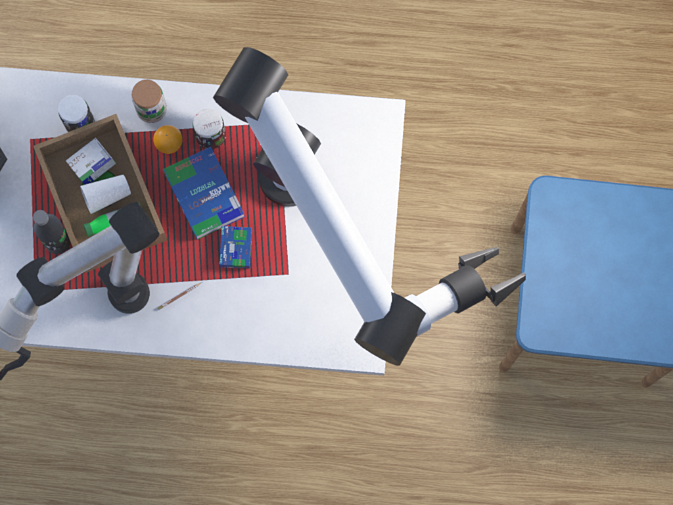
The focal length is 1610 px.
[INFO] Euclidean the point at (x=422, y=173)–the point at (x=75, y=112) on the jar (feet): 3.8
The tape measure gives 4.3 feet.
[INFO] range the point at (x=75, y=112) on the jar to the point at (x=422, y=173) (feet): 4.3
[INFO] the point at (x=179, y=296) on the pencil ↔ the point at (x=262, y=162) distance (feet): 1.5
